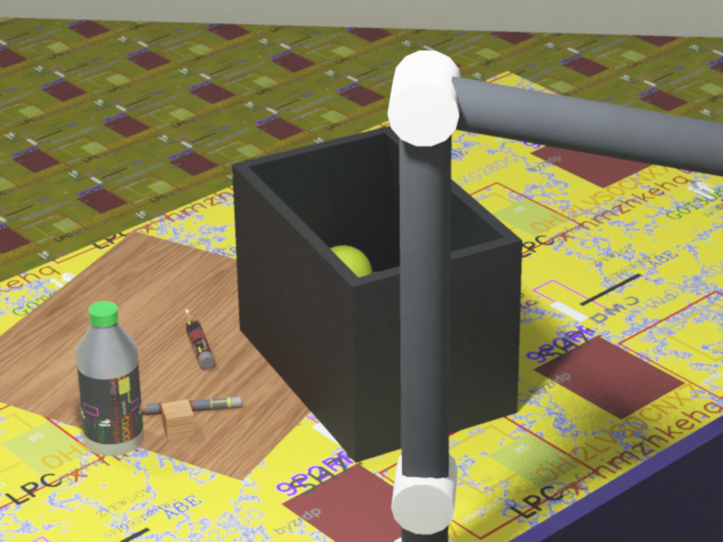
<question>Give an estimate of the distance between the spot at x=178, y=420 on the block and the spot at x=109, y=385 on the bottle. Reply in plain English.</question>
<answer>roughly 0.1 meters</answer>
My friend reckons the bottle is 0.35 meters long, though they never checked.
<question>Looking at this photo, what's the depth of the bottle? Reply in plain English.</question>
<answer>Somewhere near 2.27 meters.</answer>
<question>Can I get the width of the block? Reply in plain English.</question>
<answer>It's about 0.03 meters across.</answer>
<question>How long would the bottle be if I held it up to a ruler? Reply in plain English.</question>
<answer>It measures roughly 0.17 meters.</answer>
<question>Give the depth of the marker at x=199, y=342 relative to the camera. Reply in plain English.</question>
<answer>2.48 meters or so.</answer>
